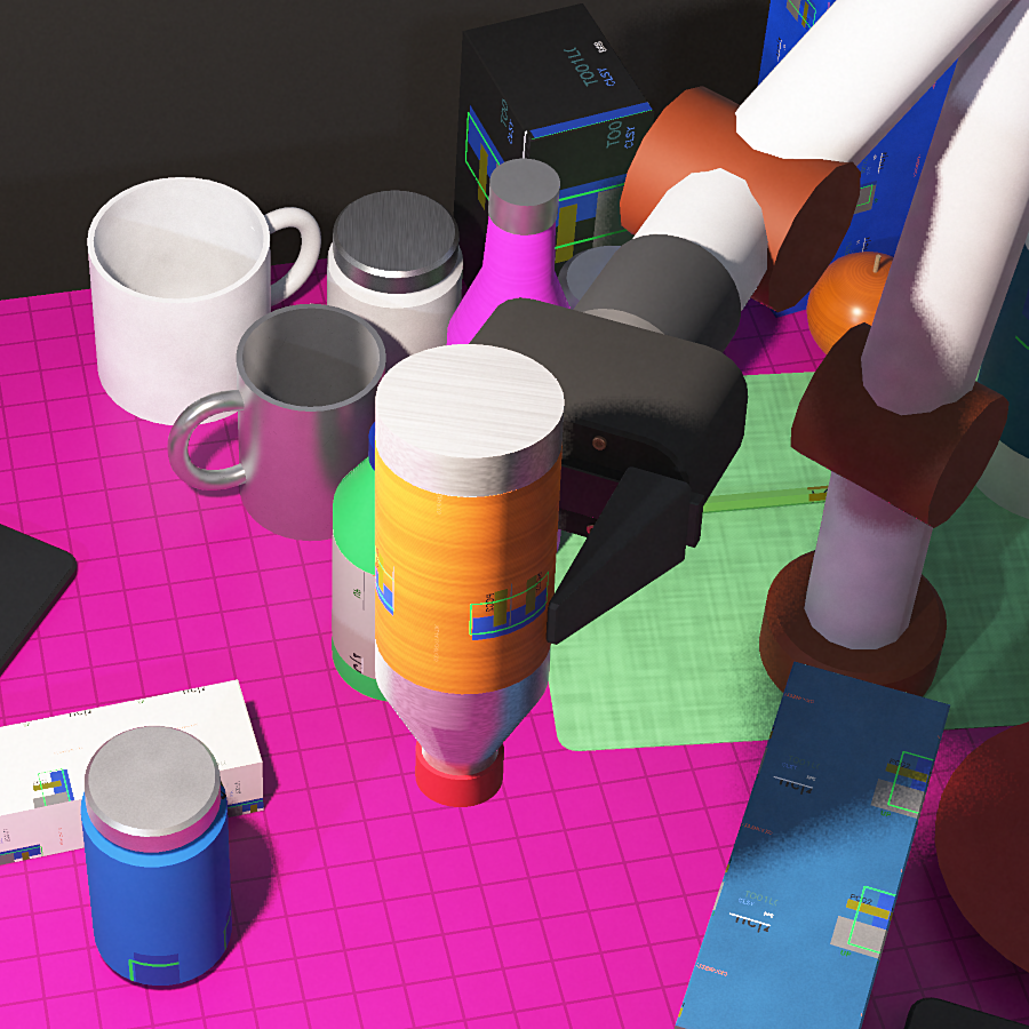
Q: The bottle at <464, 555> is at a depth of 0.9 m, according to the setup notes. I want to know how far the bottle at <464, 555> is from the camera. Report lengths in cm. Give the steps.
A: Depth ≈ 90.0 cm (given)
There's nothing to calculate: the depth is 90.0 cm.
